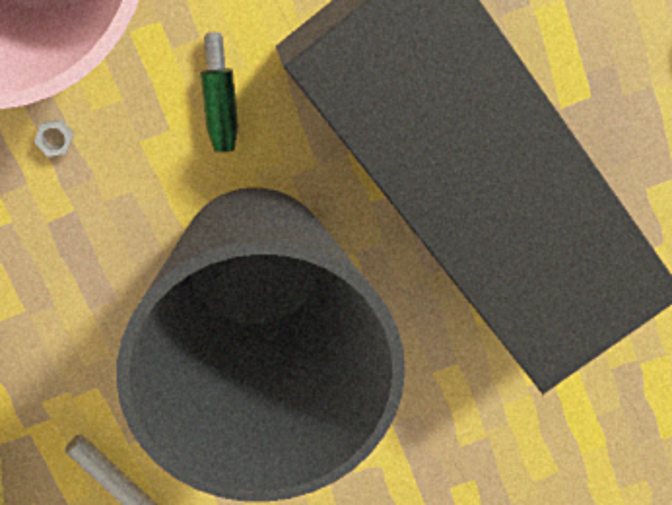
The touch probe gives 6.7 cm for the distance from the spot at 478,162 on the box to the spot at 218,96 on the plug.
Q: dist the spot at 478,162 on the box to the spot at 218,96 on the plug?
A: You said it's 6.7 cm.
